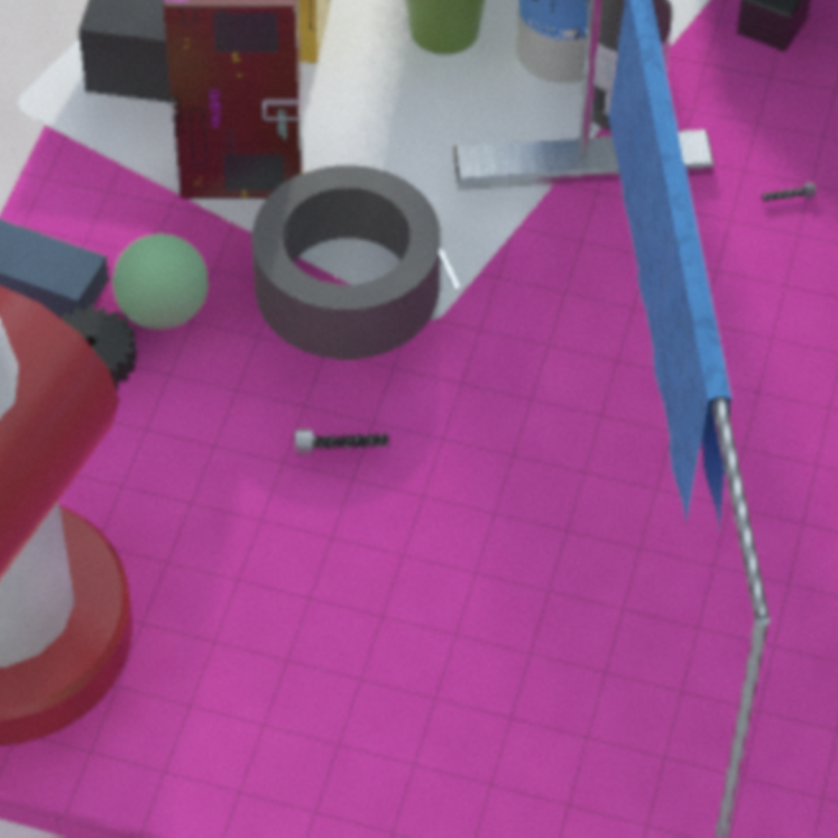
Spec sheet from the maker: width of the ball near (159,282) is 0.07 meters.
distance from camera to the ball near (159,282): 2.11 meters
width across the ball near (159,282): 0.07 meters
